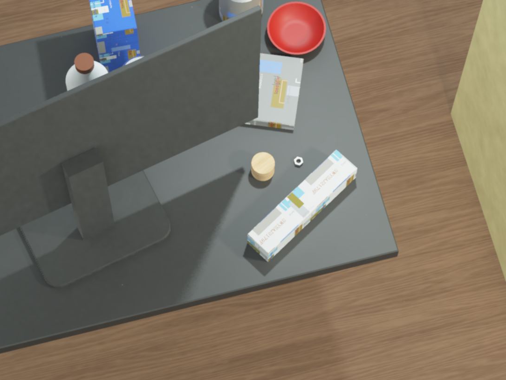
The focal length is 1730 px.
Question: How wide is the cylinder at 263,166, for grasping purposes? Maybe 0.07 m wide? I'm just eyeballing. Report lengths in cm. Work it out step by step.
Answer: Depth ≈ 279.6 cm
Opposite edges: (251, 166), (274, 166)
Apparent size = 274 - 251 = 23 px
True size = depth * apparent size / focal length = 279.6 * 23 / 1730 = 3.7 cm
